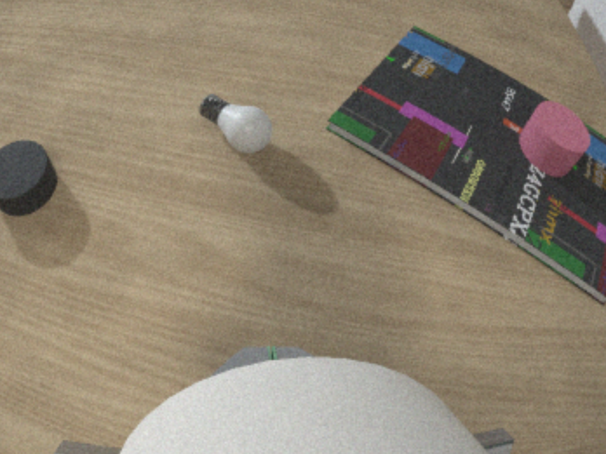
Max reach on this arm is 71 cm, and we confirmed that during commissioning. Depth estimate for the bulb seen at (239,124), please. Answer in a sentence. The z-distance from the camera to the bulb seen at (239,124) is 25.5 cm.
